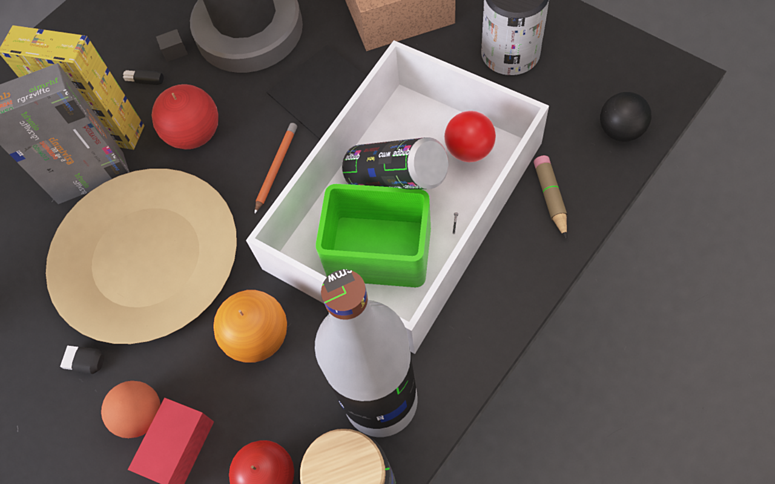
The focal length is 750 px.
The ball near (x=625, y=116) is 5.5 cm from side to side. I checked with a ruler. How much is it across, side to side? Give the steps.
Physical size: about 5.5 cm (given)
No estimate is needed, so the answer is 5.5 cm.
